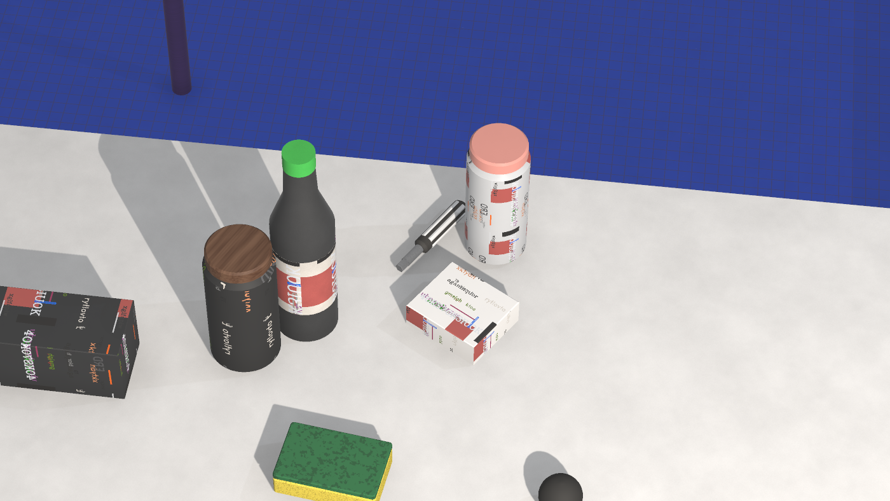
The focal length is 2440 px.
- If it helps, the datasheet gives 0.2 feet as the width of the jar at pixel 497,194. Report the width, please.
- 0.2 feet
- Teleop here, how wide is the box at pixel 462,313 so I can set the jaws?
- 0.3 feet
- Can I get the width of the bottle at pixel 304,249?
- 0.2 feet
